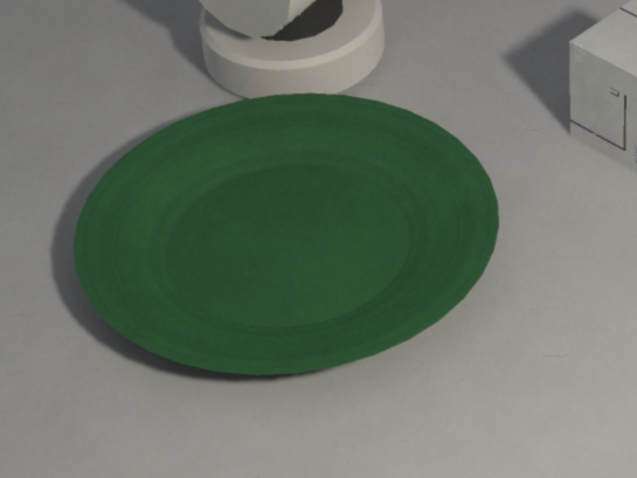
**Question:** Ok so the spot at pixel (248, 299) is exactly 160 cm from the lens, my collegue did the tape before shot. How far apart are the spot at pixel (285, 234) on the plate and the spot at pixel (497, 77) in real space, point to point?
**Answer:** About 26 cm.

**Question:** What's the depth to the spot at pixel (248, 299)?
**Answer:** 160 cm.

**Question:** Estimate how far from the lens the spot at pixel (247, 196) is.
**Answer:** About 169 cm.

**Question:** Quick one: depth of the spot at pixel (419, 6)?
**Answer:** About 187 cm.

